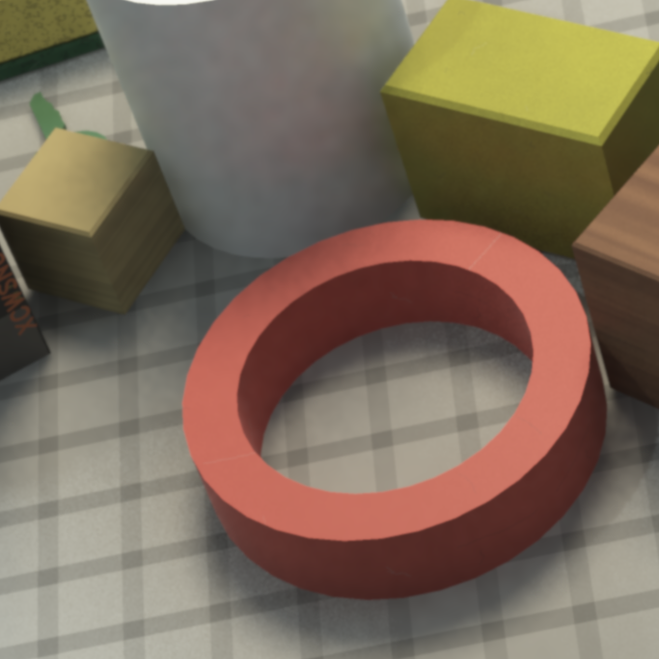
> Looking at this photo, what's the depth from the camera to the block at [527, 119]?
Approx. 76.7 centimeters.
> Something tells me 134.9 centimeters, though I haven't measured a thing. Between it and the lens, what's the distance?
Approx. 76.7 centimeters.
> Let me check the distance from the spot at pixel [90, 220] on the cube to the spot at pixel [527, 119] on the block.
Approx. 12.3 centimeters.
